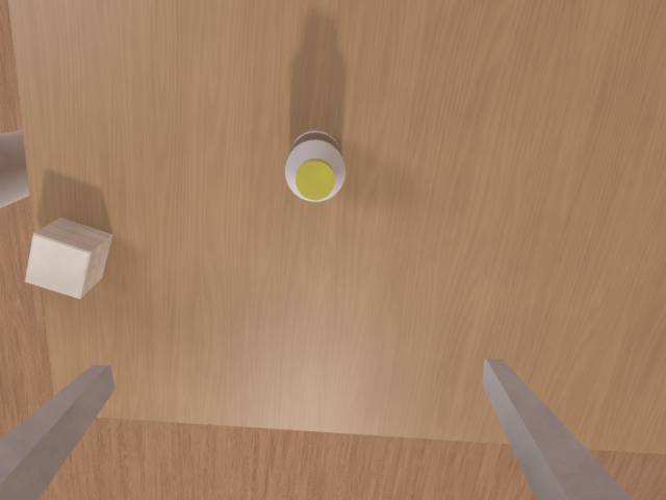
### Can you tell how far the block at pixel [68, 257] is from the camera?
Depth: 431 millimeters.

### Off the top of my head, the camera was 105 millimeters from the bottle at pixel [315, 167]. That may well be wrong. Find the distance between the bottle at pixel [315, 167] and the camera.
Roughly 353 millimeters from the viewpoint.

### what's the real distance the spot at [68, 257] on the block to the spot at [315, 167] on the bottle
The distance is about 252 millimeters.

